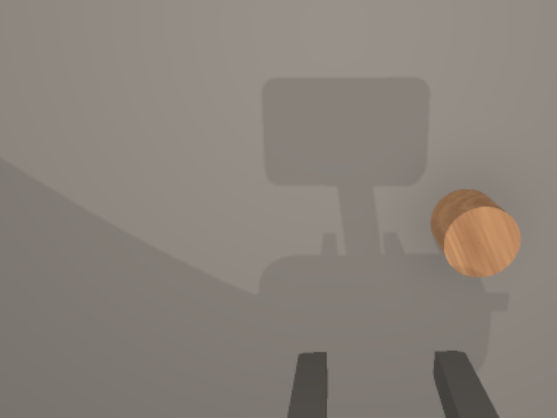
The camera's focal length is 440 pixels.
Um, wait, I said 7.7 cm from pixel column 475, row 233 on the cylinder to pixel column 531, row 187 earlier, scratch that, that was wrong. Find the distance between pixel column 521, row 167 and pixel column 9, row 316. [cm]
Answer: 34.4 cm or so.
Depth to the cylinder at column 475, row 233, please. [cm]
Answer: About 22.4 cm.
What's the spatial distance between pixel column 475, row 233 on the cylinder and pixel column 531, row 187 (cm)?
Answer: approx 5.8 cm
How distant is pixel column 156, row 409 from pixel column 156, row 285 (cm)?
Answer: About 10.1 cm.
